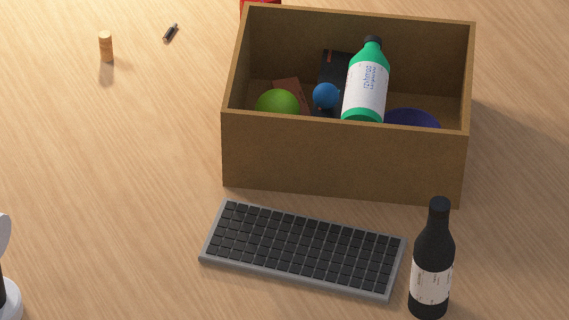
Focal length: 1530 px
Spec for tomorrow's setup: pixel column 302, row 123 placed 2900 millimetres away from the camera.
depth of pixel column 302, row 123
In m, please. 2.35 meters.
